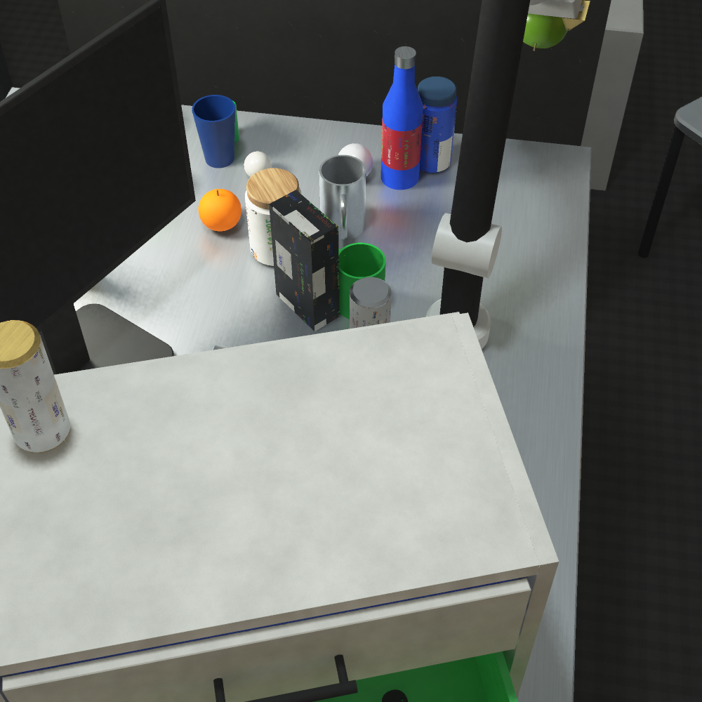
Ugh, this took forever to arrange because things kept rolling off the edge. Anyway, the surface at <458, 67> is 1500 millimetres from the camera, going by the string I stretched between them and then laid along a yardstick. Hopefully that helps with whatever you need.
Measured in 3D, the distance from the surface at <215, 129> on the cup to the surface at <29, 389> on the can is 610 millimetres.
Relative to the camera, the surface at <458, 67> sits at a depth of 1500 millimetres.
